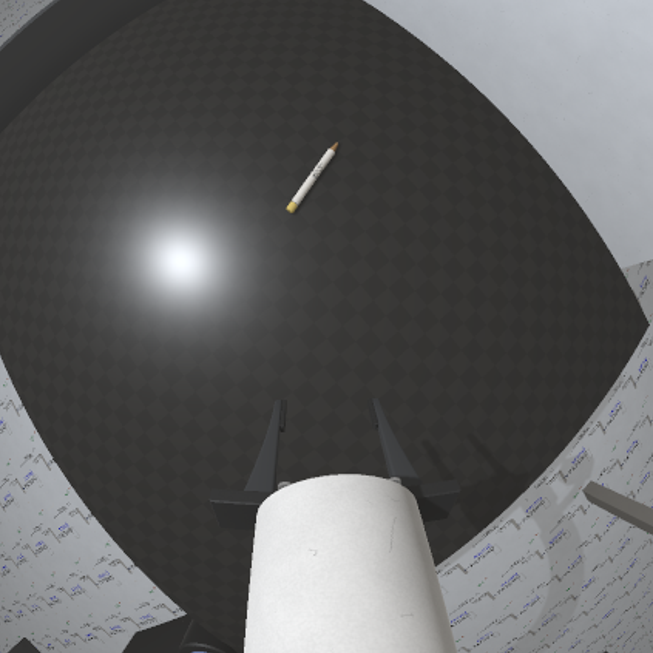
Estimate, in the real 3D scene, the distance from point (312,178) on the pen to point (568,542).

~177.9 cm

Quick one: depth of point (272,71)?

~37.7 cm

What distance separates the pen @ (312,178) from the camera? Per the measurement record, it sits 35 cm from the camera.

35 cm

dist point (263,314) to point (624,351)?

~48.3 cm

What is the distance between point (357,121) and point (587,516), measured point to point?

~170.7 cm

